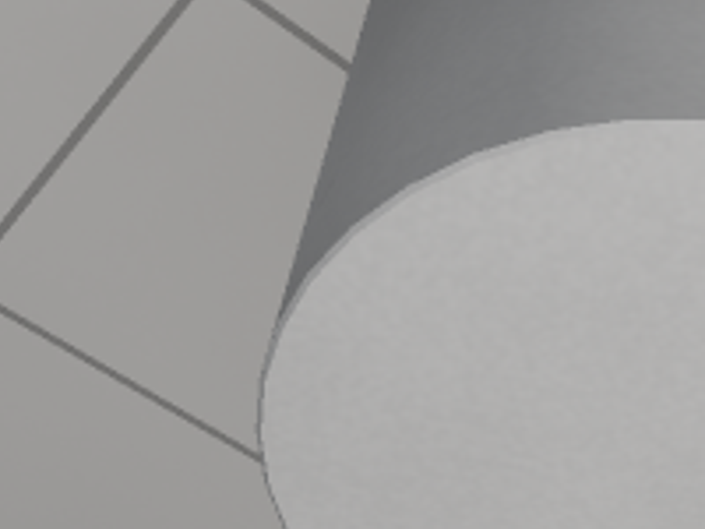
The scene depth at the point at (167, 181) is 153 millimeters.
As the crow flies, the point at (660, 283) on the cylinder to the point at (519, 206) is 10 millimeters.
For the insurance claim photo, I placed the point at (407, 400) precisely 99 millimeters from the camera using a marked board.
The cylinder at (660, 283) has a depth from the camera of 91 millimeters.
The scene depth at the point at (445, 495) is 104 millimeters.
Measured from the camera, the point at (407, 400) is 99 millimeters away.
